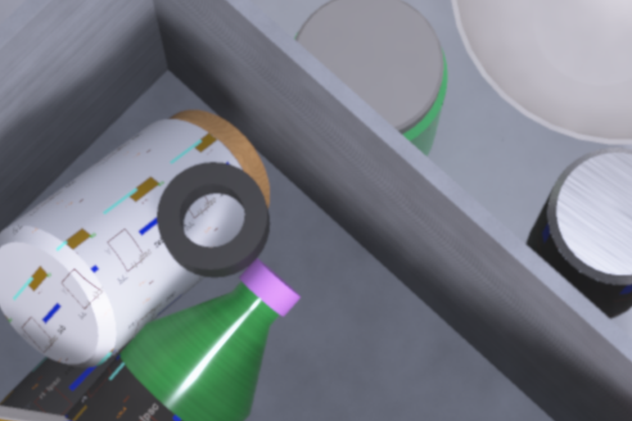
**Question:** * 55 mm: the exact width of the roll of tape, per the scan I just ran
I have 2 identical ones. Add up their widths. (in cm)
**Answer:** Going by the figure you gave, it's 11 cm.

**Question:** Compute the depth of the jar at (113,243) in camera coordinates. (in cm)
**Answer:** It's 85.4 cm away.

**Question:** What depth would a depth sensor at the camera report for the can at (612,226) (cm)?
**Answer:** Depth: 90.8 cm.

